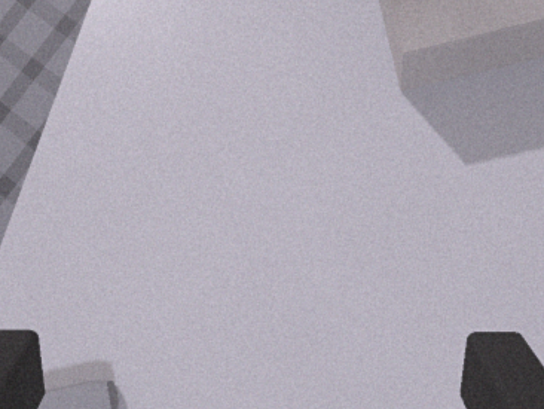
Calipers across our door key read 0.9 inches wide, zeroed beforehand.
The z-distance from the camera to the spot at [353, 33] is 11.9 inches.
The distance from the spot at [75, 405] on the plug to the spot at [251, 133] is 5.1 inches.
